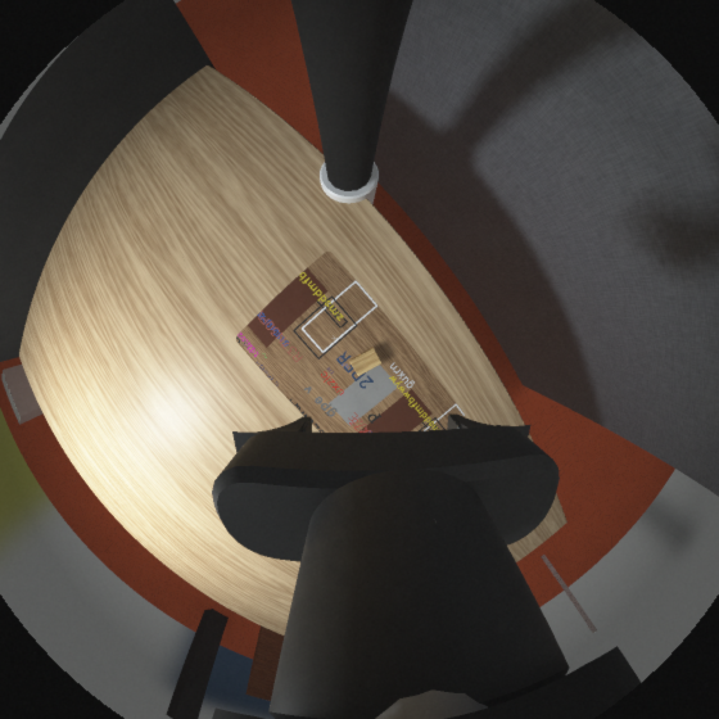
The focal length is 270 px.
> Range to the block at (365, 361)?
I'd estimate 0.393 m.
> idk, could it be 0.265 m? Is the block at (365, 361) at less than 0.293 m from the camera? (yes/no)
No.
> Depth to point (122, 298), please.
Its depth is about 0.367 m.
